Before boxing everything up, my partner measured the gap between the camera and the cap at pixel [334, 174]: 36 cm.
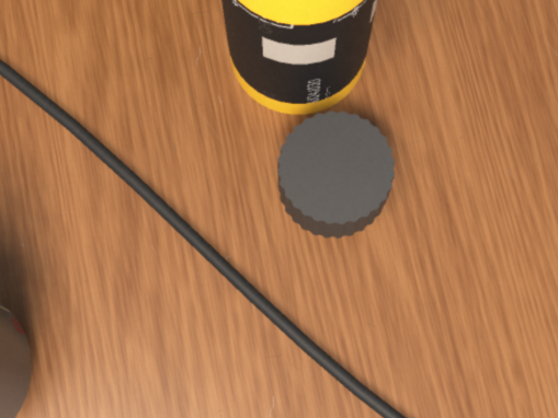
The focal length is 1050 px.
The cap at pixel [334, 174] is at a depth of 36 cm.
